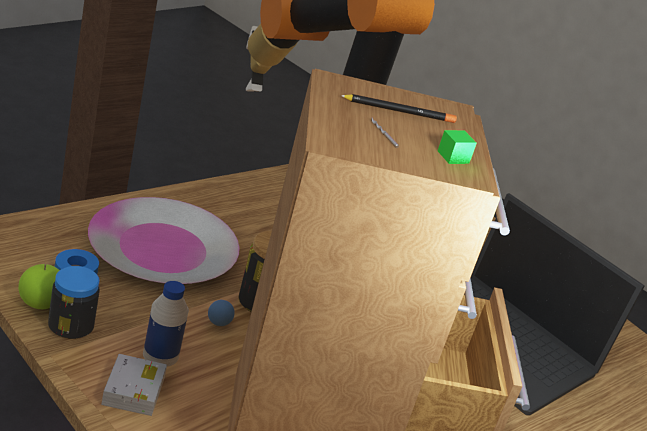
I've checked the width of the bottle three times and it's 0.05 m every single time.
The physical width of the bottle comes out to 0.05 m.
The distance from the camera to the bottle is 1.4 m.
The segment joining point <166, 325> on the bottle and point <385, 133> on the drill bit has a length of 0.47 m.
